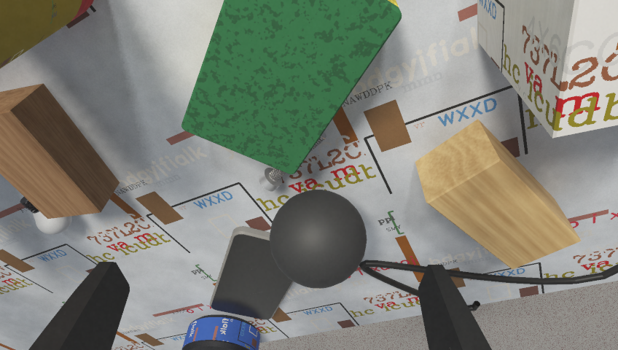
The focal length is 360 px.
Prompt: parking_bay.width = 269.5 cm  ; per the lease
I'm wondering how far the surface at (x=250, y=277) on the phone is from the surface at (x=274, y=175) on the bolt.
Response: Around 13.5 cm.

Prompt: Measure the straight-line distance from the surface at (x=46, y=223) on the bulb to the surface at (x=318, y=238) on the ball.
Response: Around 21.2 cm.

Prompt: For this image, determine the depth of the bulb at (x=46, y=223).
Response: Around 27.1 cm.

